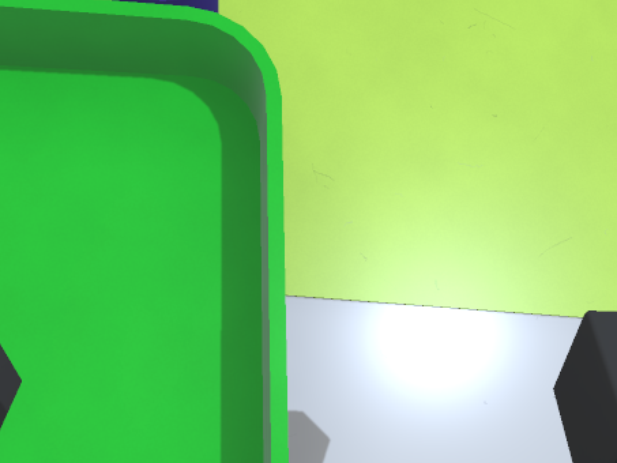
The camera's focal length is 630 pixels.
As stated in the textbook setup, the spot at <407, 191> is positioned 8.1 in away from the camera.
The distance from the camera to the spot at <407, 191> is 8.1 in.
